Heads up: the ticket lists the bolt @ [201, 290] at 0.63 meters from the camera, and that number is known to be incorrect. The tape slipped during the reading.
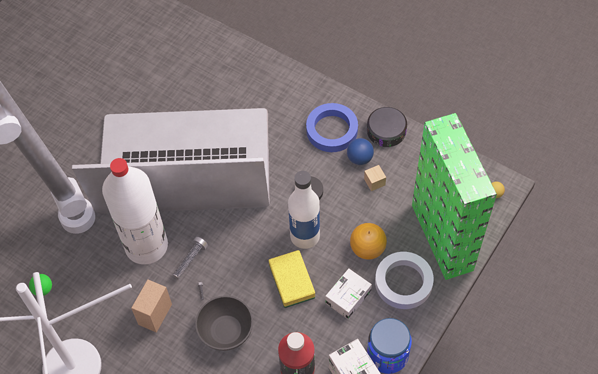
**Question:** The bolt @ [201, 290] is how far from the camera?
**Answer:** 1.95 meters

